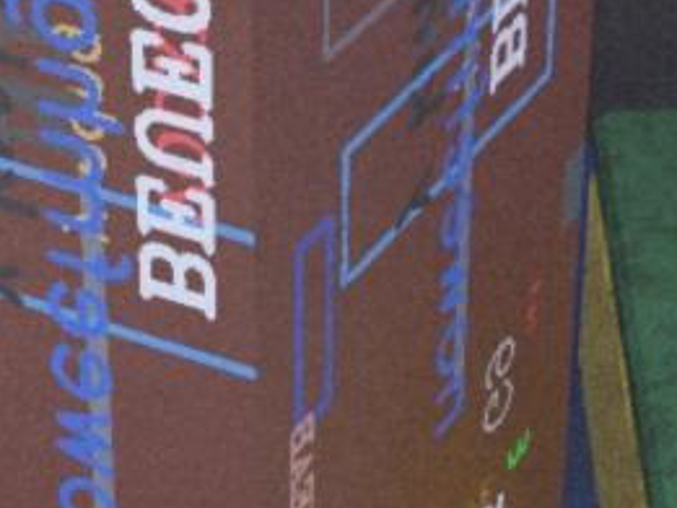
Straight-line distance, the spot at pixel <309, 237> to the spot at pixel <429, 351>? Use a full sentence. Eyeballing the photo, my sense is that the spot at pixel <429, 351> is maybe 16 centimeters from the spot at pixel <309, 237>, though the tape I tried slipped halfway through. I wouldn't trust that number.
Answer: Taking depth into account, the spot at pixel <309, 237> and the spot at pixel <429, 351> are 2.7 centimeters apart.
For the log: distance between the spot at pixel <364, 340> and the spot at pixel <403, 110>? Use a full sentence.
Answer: A string stretched from the spot at pixel <364, 340> to the spot at pixel <403, 110> would measure 1.7 centimeters.
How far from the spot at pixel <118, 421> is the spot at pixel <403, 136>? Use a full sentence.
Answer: Taking depth into account, the spot at pixel <403, 136> and the spot at pixel <118, 421> are 2.7 centimeters apart.
